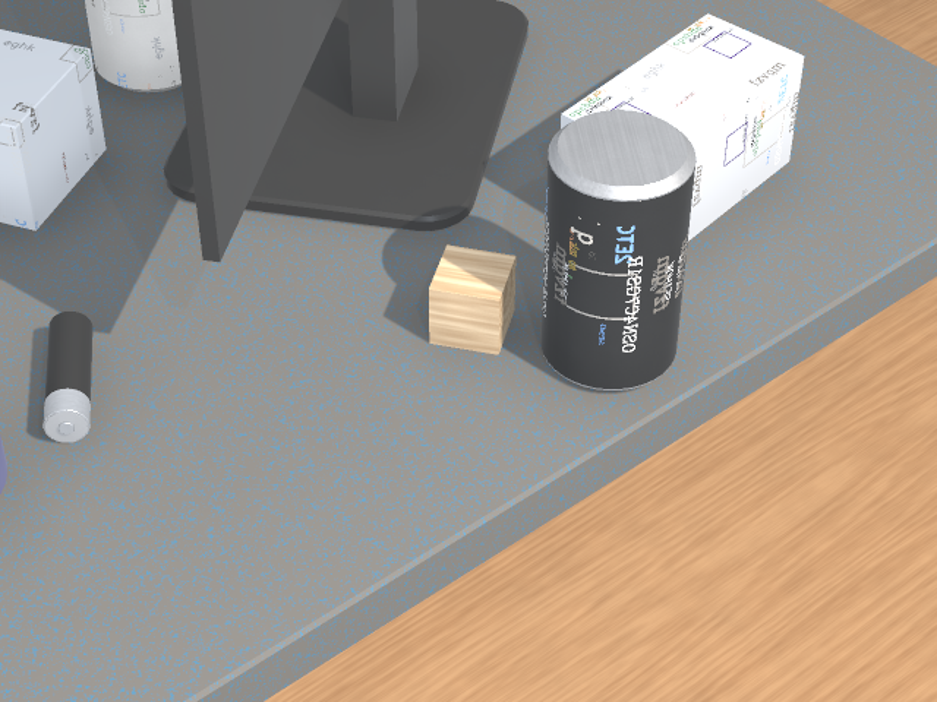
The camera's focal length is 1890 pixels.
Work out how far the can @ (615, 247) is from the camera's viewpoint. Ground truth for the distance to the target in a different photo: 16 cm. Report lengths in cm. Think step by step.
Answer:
Physical size ≈ 13.3 cm
Edge pixels: (609, 390), (624, 109)
Apparent size = √((624 − 609)² + (390 − 109)²) = 281 px
Distance = focal length × physical size / apparent size = 1890 × 13.3 / 281 = 89.5 cm
